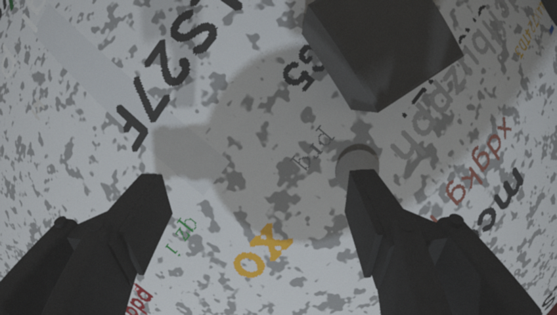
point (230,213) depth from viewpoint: 0.133 m
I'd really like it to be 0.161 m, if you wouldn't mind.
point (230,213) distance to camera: 0.133 m
